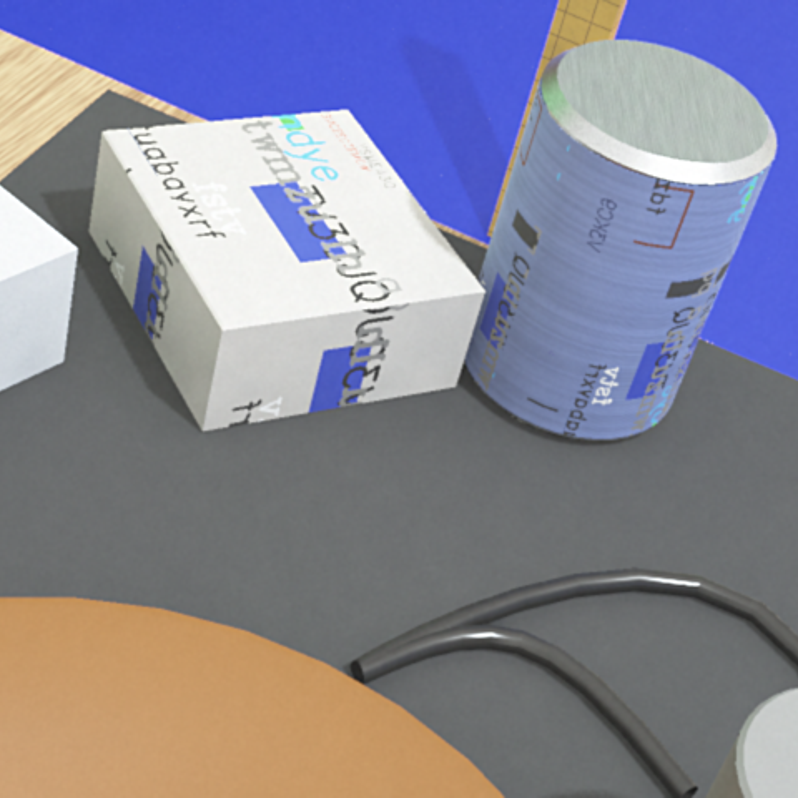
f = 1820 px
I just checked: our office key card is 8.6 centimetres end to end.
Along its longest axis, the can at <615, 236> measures 12.6 centimetres.
